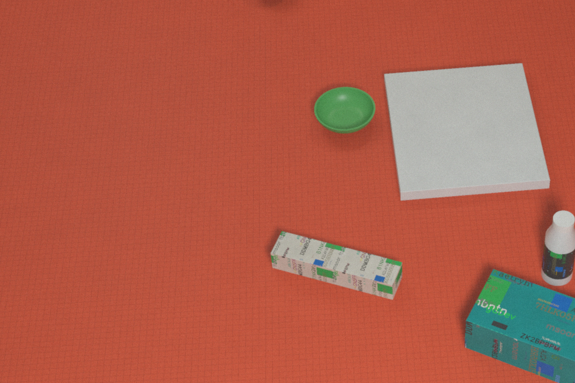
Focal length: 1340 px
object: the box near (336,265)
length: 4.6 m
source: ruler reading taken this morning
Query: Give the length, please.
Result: Roughly 0.19 m. The 4.6 m figure must have the wrong number or unit.
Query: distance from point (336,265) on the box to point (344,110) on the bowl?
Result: Approx. 0.34 m.
